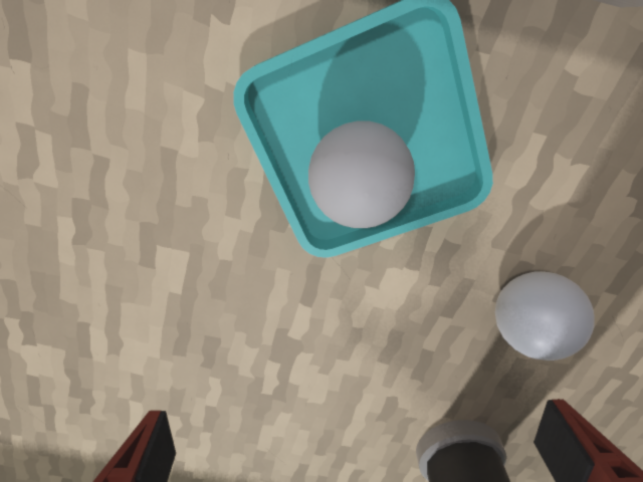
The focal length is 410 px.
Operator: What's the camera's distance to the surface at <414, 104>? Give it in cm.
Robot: Roughly 27cm.
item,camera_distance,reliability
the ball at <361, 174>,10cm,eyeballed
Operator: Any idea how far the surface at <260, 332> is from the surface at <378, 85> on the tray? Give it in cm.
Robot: Roughly 23cm.
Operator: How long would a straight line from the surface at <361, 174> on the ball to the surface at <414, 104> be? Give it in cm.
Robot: Roughly 8cm.
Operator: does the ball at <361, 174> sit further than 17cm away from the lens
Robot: Yep.
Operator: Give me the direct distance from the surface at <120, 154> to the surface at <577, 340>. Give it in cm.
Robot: Roughly 35cm.
